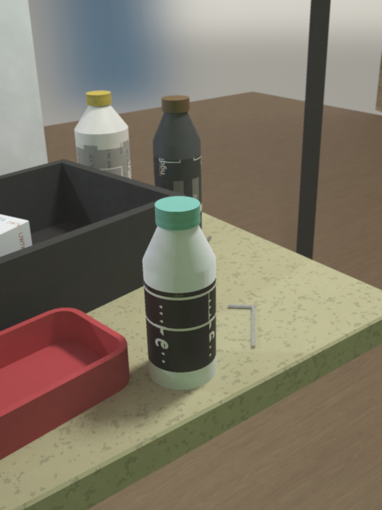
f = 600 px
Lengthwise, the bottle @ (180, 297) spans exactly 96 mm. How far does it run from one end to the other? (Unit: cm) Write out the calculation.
True span = 9.6 cm, as given
There's nothing to calculate: the length is 9.6 cm.
